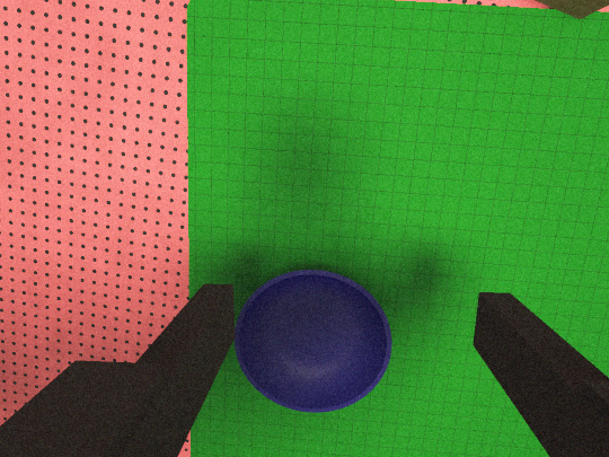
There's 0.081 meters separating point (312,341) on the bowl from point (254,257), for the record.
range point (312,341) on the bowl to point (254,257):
0.081 meters
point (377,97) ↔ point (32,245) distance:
0.291 meters
